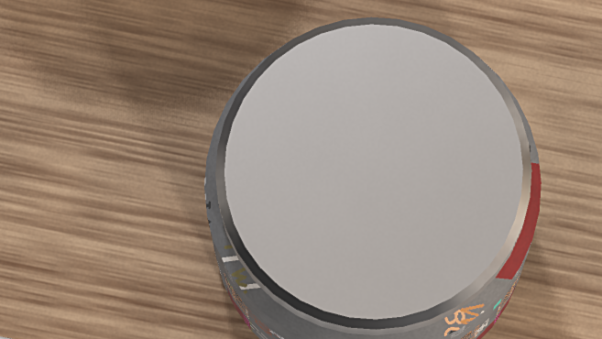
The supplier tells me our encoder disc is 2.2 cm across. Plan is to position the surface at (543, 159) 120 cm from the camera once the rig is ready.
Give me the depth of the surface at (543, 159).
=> 97.3 cm or so.
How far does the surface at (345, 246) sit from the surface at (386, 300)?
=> Close to 1.5 cm.
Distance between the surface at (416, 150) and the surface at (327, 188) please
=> About 2.1 cm apart.
